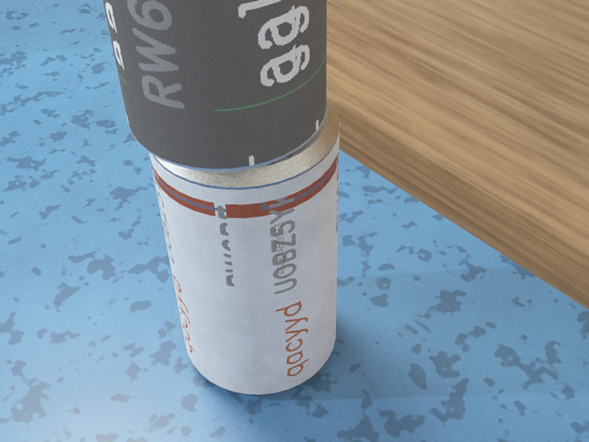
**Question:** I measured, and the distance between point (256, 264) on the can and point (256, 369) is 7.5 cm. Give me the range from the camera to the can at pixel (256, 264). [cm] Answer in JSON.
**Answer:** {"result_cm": 34.7}

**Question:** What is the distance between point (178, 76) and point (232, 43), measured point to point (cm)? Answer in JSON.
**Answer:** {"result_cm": 2.4}

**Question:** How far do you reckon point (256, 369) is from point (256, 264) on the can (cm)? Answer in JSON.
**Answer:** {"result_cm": 7.5}

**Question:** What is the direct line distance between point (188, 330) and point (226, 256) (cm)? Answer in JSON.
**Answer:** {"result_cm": 7.8}

